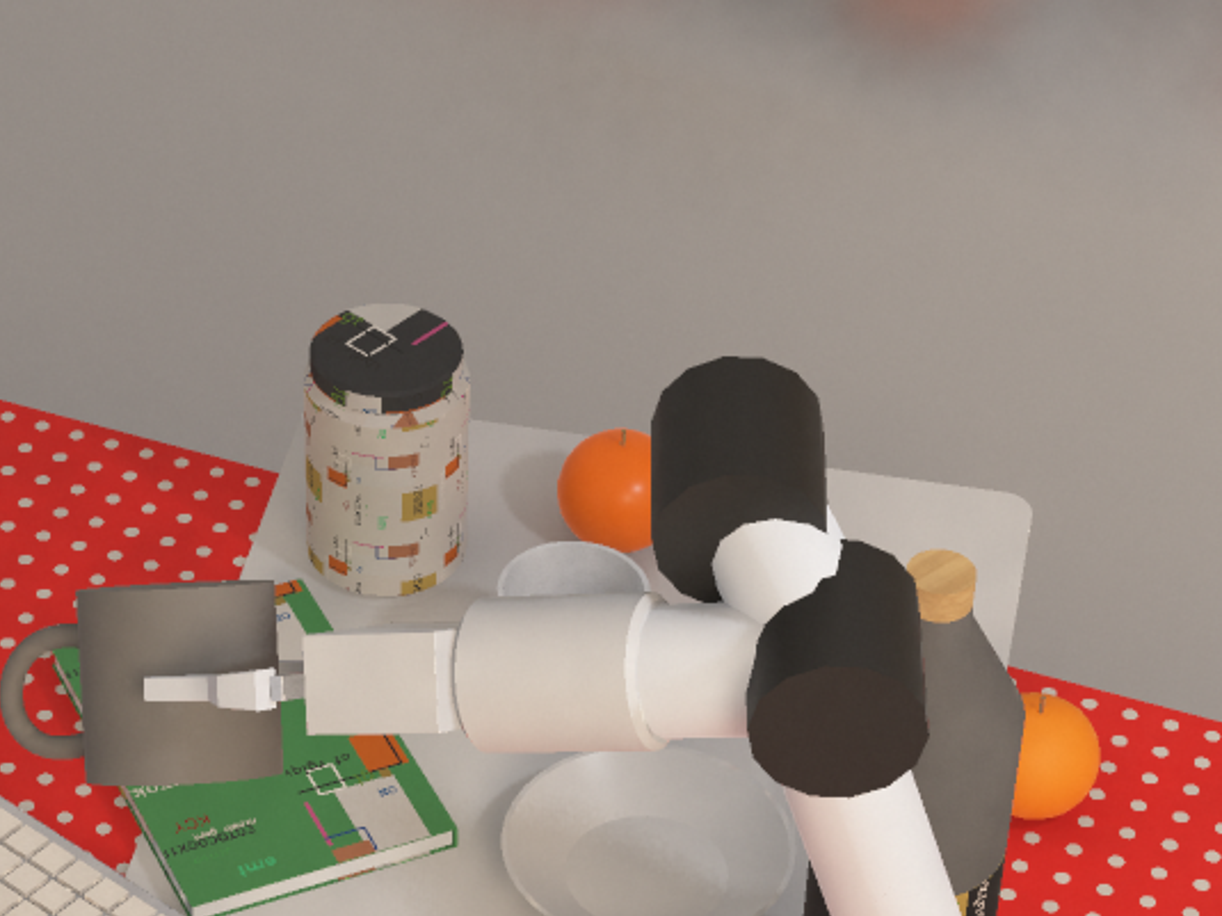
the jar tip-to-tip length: 16 cm.
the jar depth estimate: 210 cm.
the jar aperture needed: 8 cm.
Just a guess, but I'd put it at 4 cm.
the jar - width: 8 cm.
